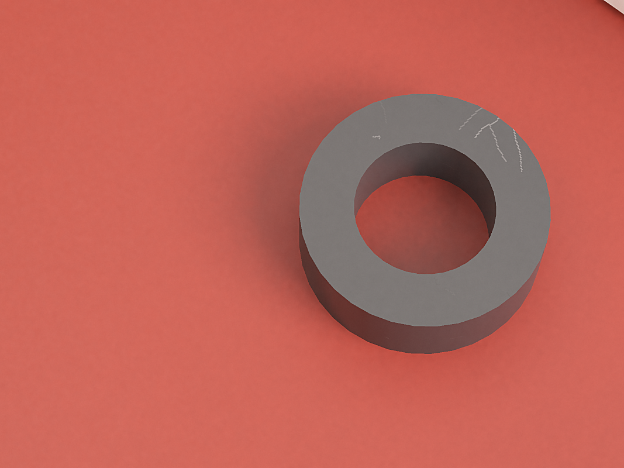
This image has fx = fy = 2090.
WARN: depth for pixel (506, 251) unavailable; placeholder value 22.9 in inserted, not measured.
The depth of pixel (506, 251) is 18.3 in.
